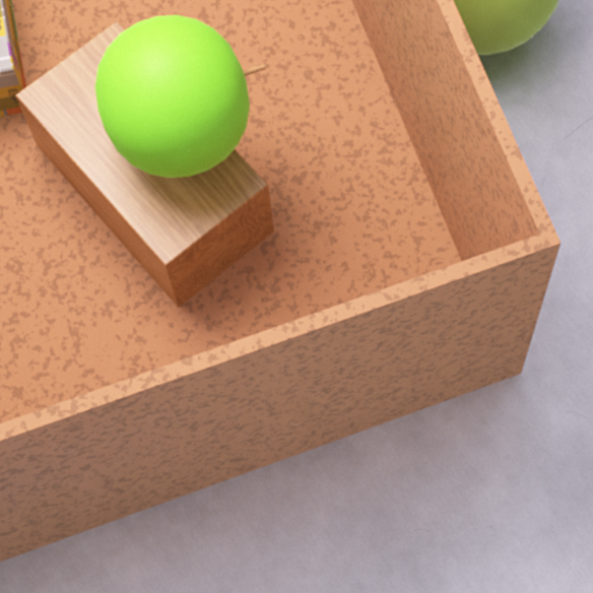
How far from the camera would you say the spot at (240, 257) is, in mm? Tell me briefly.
About 820 mm.
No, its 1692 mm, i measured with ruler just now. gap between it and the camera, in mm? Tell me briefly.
1692 mm.
